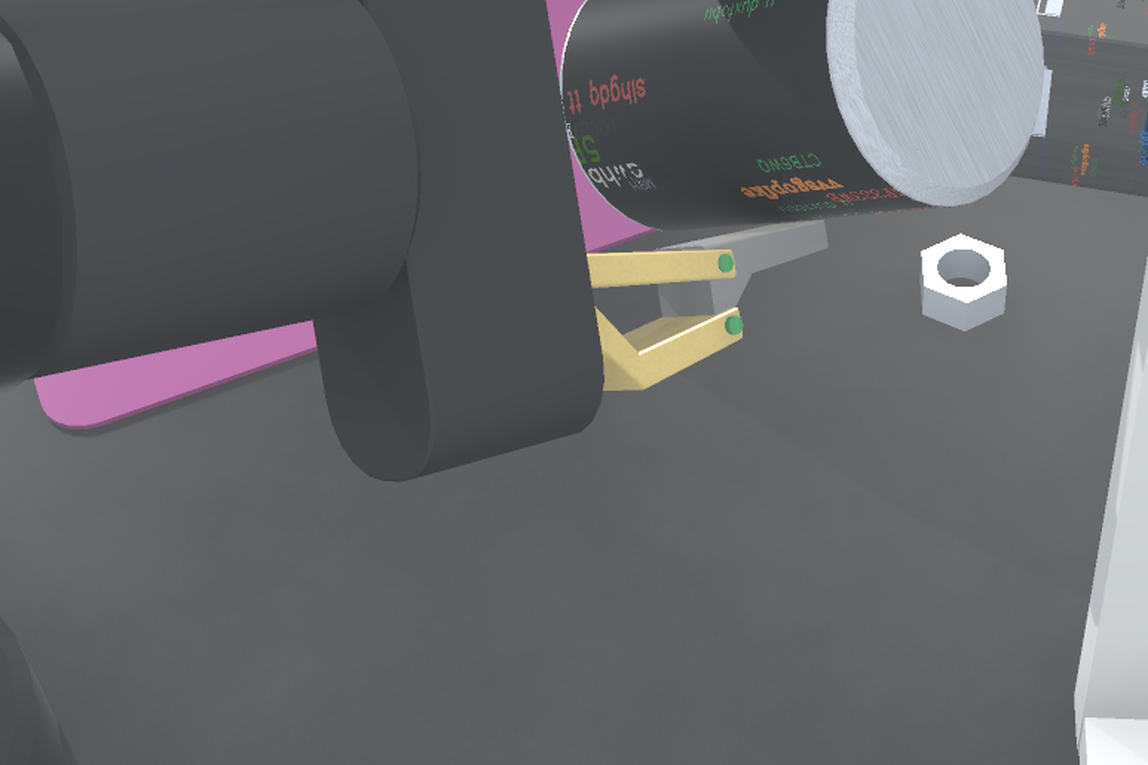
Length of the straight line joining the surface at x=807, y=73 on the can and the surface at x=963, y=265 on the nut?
Roughly 19.8 centimeters.

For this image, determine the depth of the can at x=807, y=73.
Roughly 47.1 centimeters.

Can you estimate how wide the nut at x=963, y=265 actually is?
Roughly 2.6 centimeters.

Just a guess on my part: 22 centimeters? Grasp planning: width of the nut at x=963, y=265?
Roughly 2.6 centimeters.

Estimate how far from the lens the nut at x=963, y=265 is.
Roughly 65.6 centimeters.

